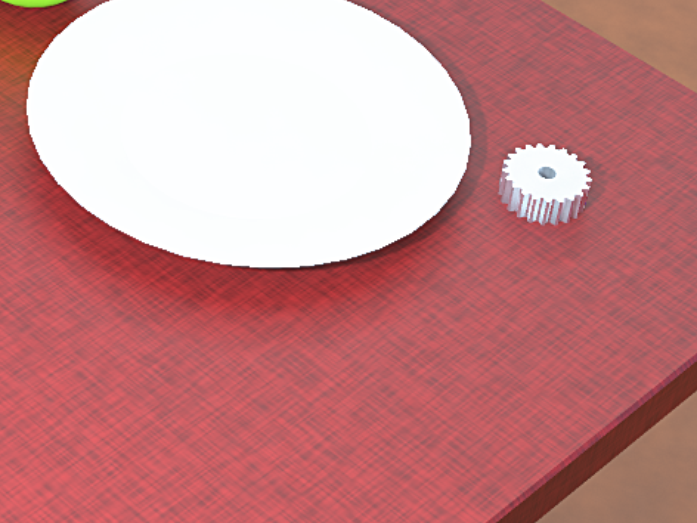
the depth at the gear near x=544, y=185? 45 in
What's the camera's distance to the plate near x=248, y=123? 46.7 in
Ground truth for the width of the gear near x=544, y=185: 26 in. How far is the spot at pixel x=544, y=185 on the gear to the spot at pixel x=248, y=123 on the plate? 5.7 in
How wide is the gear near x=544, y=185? That 26 in doesn't fit this picture. I'd estimate 1.6 in.
